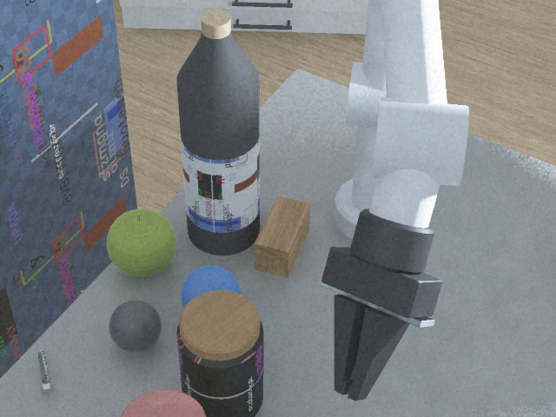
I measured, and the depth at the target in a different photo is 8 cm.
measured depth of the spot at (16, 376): 114 cm
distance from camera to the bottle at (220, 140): 113 cm
